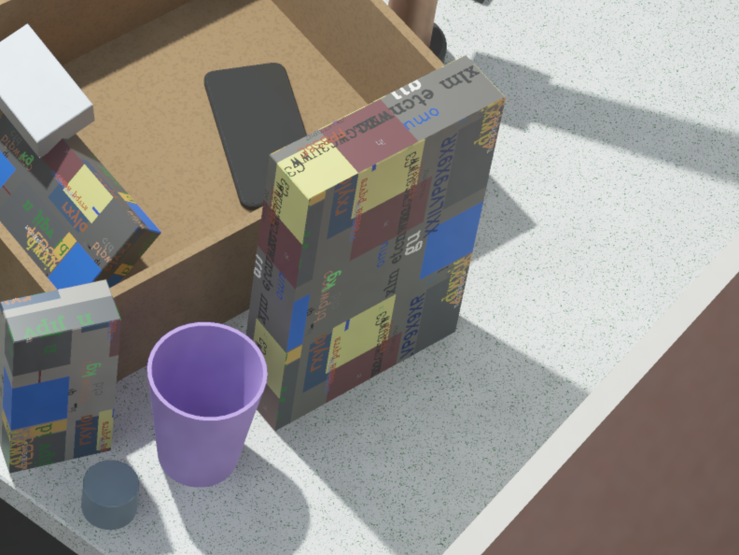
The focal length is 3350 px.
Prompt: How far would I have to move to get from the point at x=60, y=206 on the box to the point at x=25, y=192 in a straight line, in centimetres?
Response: ~4 centimetres

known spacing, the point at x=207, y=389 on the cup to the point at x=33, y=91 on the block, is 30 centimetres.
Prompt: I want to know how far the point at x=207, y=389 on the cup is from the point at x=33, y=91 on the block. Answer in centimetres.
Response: 30 centimetres

